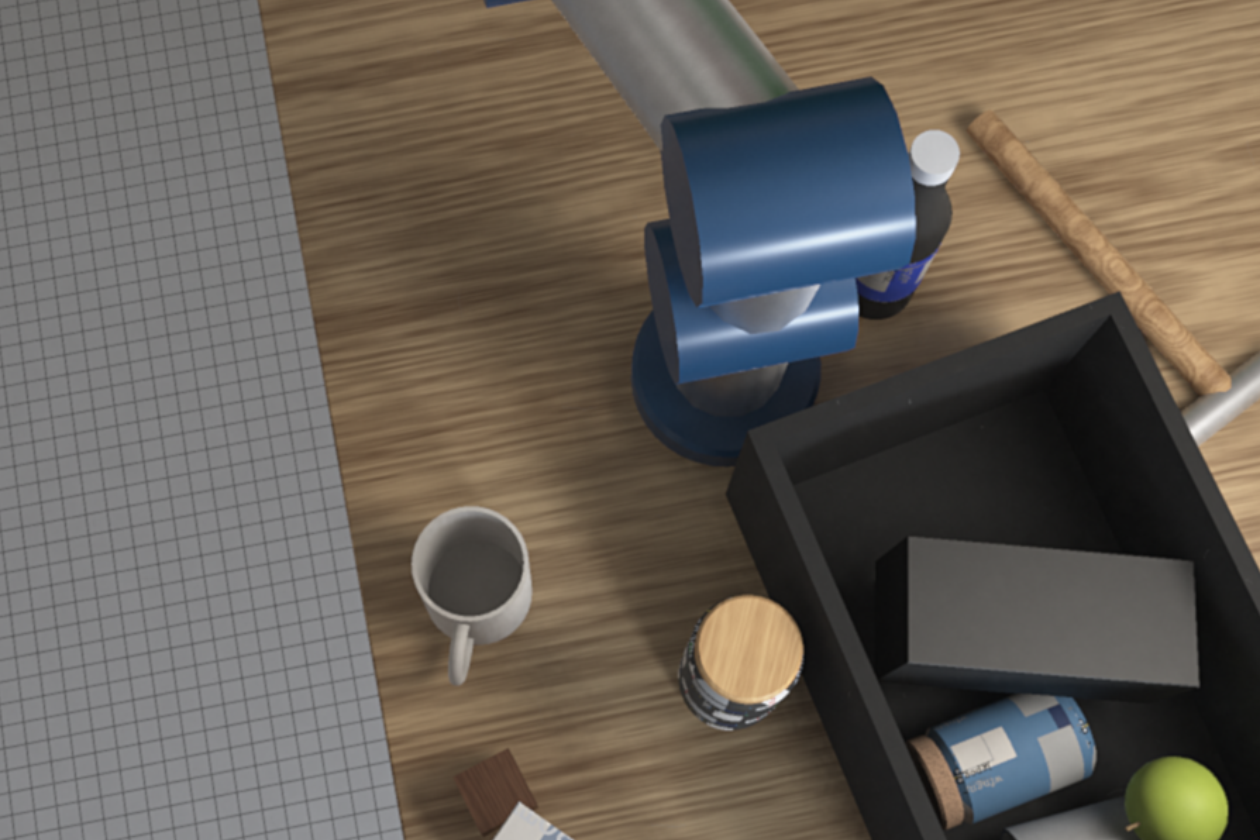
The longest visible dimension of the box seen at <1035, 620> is 7.8 in.
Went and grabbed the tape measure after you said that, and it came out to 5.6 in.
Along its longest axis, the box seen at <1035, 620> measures 5.6 in.
